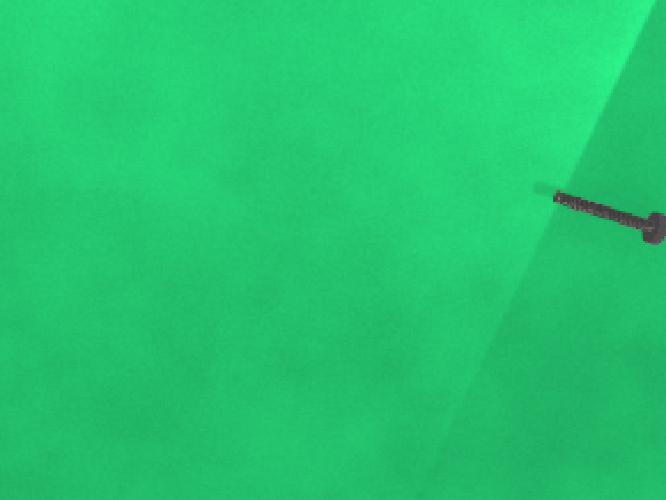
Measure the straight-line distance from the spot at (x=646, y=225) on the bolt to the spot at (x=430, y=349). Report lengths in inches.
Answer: 2.2 inches
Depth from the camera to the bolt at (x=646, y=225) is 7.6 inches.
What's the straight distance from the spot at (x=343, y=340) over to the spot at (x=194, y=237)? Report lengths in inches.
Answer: 1.7 inches
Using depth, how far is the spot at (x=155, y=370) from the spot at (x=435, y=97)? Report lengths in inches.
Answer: 3.7 inches
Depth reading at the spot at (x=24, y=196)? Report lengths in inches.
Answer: 7.5 inches
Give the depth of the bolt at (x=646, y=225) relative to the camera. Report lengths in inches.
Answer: 7.6 inches
